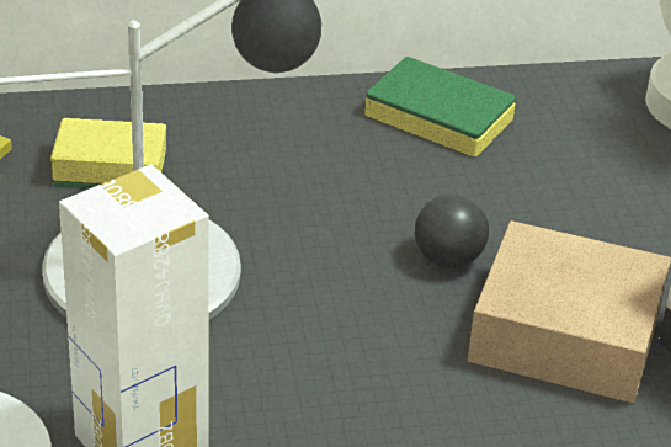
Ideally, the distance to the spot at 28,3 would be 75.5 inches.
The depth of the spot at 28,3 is 66.5 inches.
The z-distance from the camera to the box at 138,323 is 43 inches.
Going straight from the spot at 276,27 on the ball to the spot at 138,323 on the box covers 10.3 inches.
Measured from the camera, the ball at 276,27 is 48.6 inches away.
